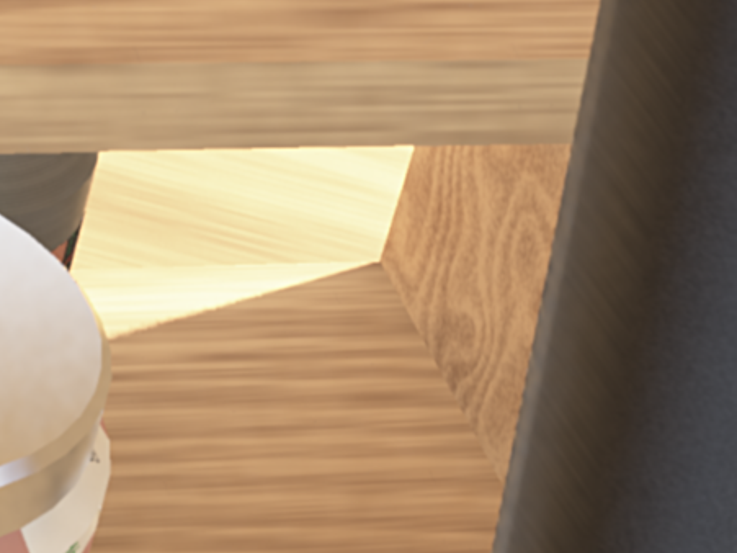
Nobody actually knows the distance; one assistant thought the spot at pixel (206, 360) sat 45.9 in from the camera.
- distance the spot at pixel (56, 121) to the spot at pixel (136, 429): 11.5 in
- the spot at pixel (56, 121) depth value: 25.3 in
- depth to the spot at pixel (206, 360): 37.5 in
